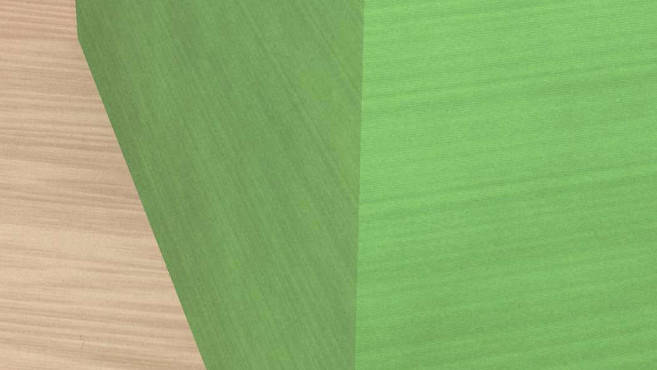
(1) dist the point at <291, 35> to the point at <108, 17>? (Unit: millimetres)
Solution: 287
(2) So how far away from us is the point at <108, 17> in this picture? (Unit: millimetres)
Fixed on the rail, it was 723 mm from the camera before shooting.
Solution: 723
